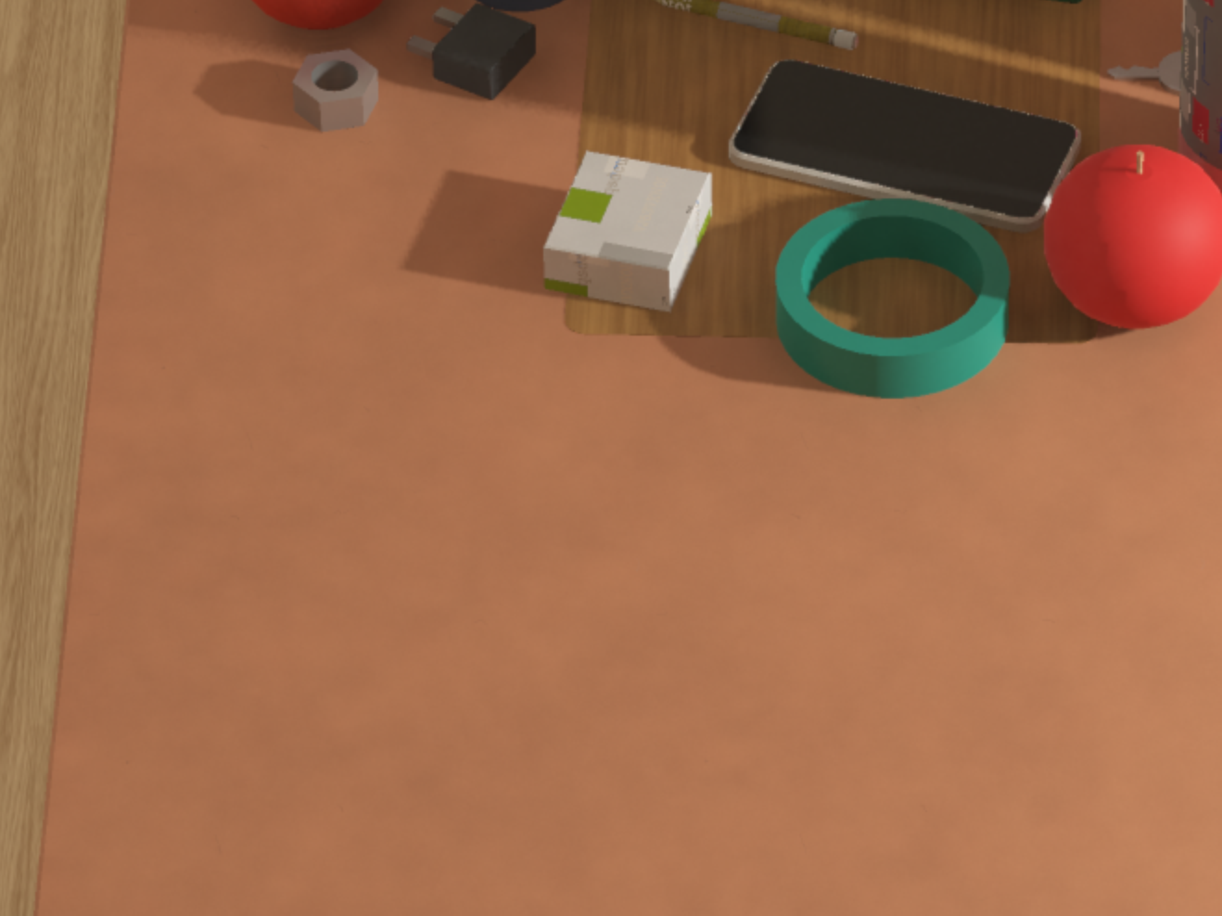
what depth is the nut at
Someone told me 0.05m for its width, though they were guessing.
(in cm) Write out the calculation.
Physical size ≈ 3.6 cm
Edge pixels: (293, 89), (377, 89)
Size in pixels = 377 - 293 = 84 px
Focal length ≈ 7840 px
Depth = focal length × physical size / size in pixels = 7840 × 3.6 / 84 = 336.0 cm
